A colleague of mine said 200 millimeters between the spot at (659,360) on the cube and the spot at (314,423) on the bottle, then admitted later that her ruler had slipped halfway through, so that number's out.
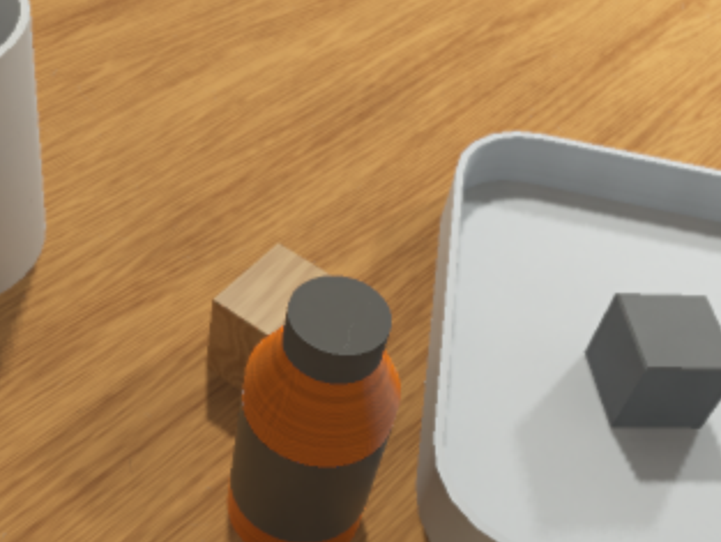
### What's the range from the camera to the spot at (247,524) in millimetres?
339

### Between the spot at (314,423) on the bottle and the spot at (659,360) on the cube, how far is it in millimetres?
154

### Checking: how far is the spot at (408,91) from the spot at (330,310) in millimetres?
280

